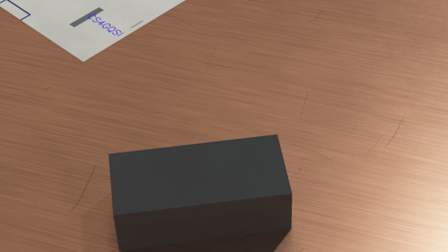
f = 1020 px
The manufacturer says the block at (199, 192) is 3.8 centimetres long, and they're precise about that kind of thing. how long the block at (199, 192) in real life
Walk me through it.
True span ≈ 3.8 cm, as given
So the length is 3.8 cm.
